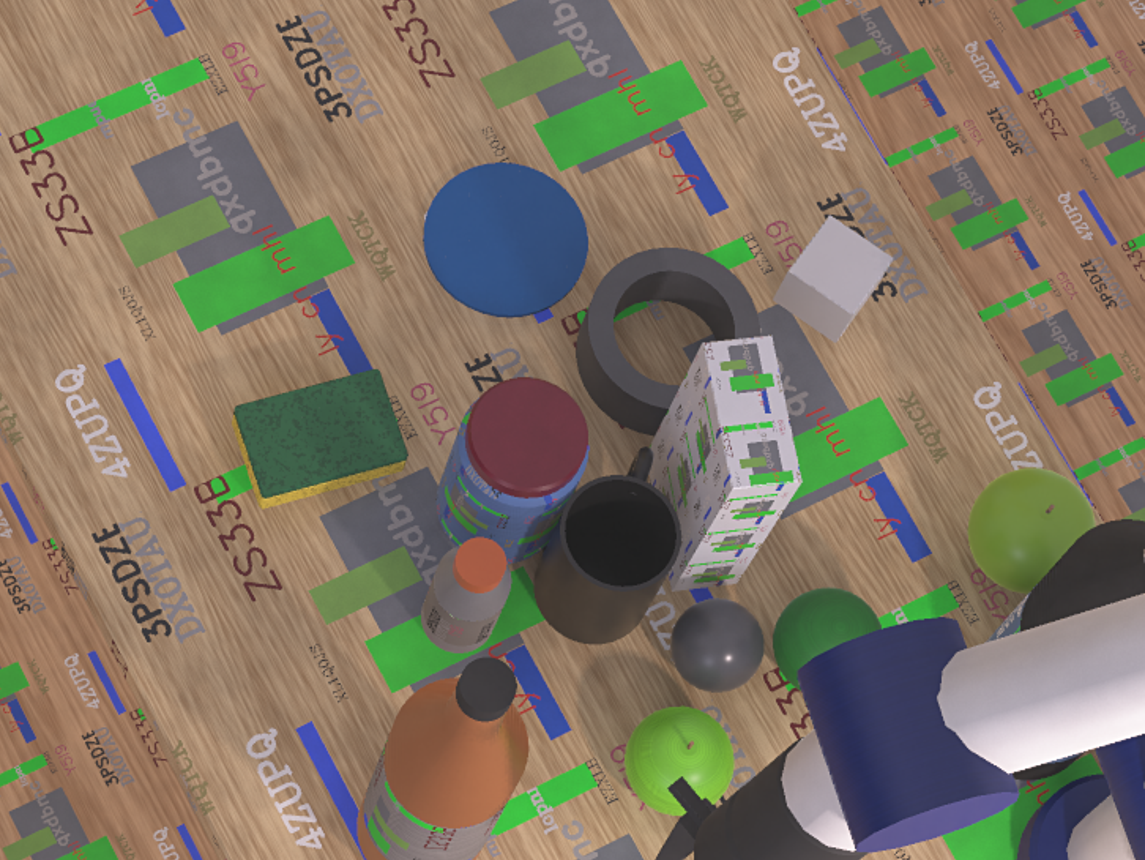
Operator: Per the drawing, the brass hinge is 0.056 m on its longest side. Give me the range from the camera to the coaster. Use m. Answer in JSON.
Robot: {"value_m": 2.29}
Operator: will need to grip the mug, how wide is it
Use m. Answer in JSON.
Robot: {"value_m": 0.07}
